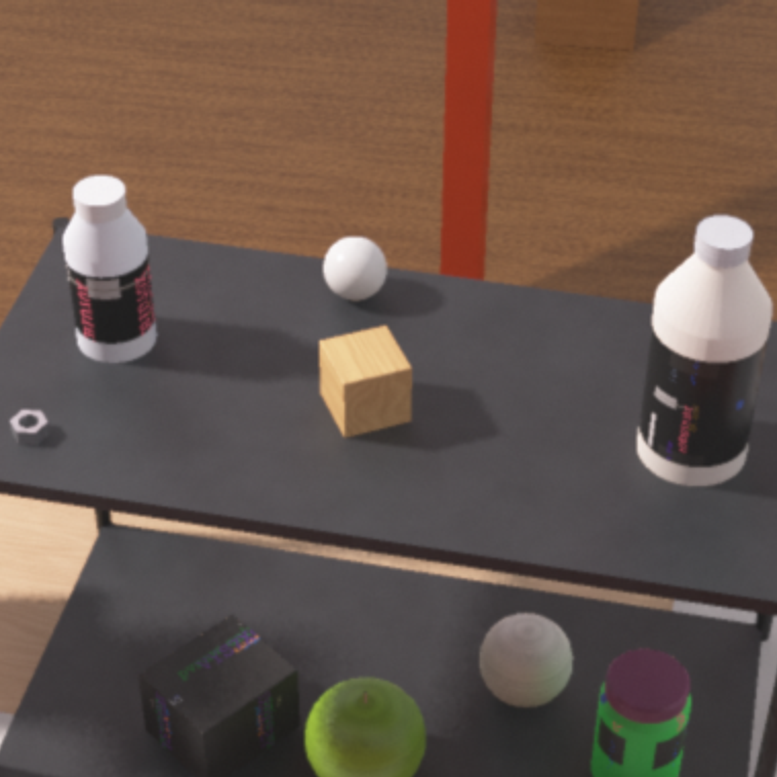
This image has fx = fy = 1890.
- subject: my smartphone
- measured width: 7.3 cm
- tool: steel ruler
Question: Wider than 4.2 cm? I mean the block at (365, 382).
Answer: yep

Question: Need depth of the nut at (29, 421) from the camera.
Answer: 114 cm

